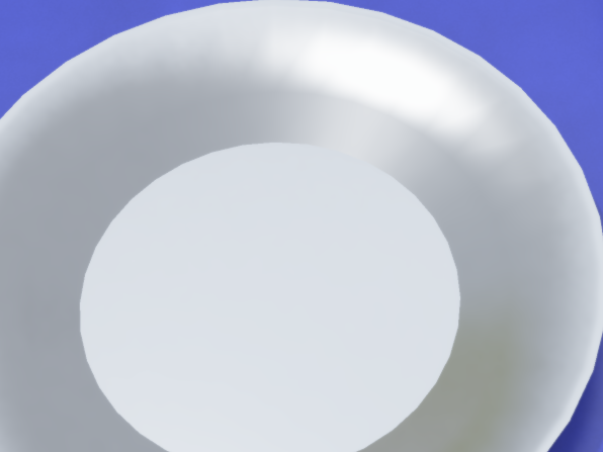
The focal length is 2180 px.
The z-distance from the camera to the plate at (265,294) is 65.3 cm.
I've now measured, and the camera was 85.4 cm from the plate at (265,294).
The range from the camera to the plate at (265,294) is 85.4 cm.
